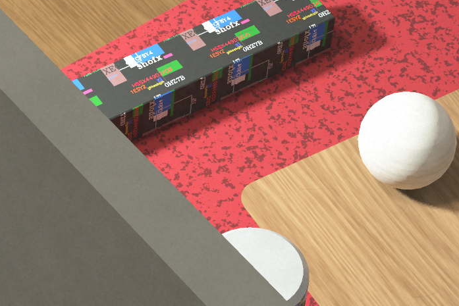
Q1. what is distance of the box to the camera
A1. 1.39 metres

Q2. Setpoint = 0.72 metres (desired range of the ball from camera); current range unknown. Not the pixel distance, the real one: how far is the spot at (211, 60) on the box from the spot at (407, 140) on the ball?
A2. 0.16 metres

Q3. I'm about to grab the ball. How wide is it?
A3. 0.07 metres

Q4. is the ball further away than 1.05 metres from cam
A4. yes

